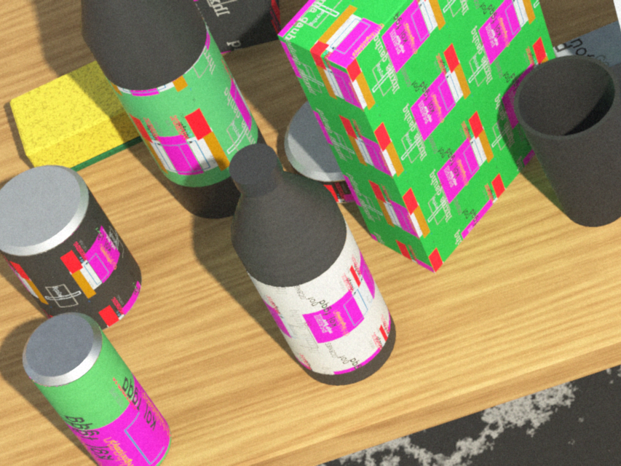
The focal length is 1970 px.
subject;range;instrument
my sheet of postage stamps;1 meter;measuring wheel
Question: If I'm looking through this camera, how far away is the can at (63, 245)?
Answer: 1.302 meters

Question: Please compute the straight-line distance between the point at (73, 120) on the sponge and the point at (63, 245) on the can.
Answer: 0.175 meters

